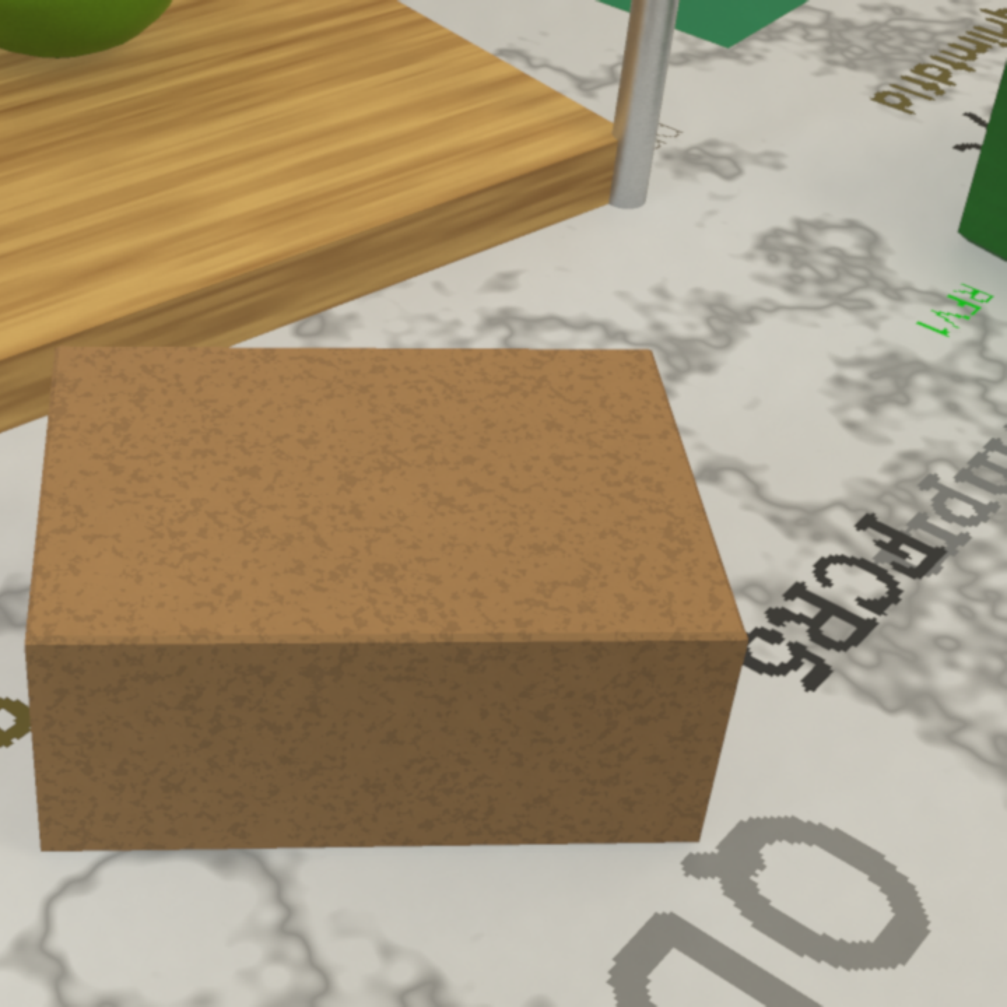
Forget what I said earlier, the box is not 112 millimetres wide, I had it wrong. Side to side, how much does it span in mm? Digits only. 95
